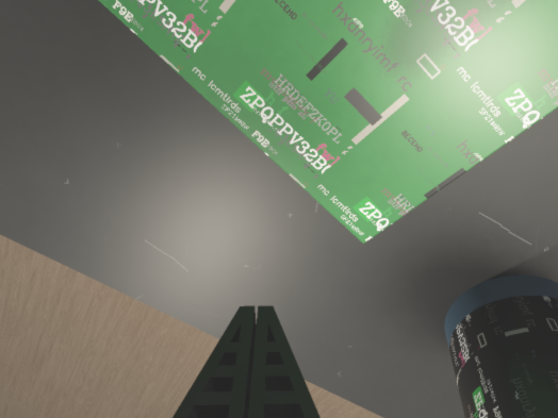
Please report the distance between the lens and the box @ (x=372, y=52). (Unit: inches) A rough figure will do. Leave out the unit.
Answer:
6
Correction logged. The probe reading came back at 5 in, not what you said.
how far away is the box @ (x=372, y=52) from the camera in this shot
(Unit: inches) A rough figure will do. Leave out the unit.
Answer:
5
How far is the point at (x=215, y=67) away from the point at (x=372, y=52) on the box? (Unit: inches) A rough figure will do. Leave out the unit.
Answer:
2
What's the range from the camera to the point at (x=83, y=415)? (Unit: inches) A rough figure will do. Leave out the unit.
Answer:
65
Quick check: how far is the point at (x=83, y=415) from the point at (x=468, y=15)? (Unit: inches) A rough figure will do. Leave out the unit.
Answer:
76
